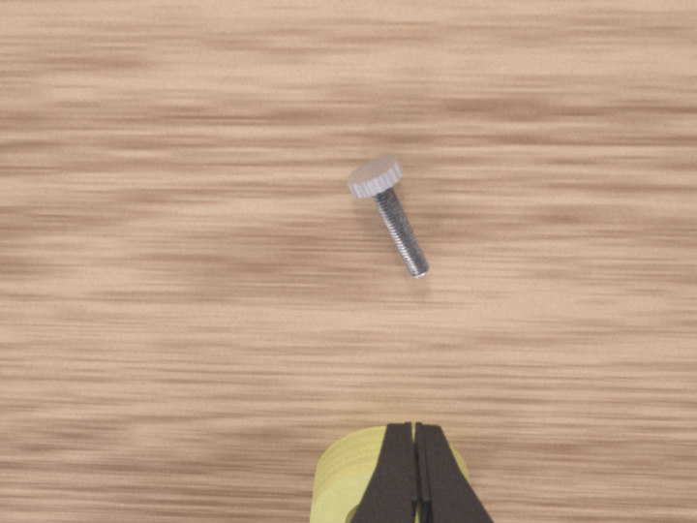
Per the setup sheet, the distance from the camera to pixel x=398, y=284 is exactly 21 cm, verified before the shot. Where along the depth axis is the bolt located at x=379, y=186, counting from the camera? Around 17.5 cm
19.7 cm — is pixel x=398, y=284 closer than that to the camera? No
